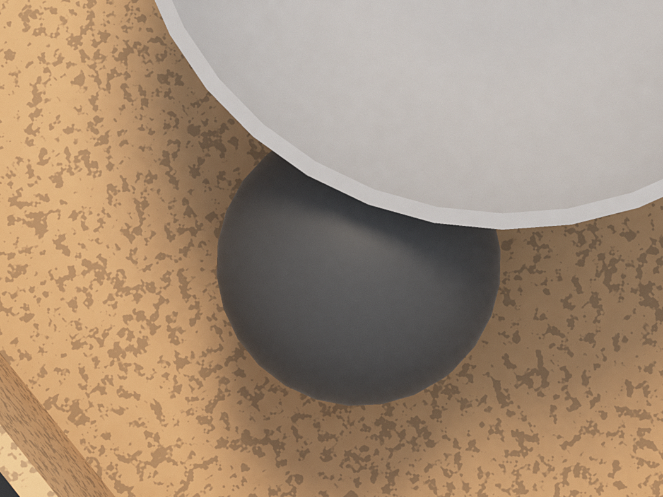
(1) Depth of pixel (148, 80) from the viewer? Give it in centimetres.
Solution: 45 centimetres
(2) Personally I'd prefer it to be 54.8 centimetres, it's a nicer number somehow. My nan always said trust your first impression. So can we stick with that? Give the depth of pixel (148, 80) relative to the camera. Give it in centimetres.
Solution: 45 centimetres
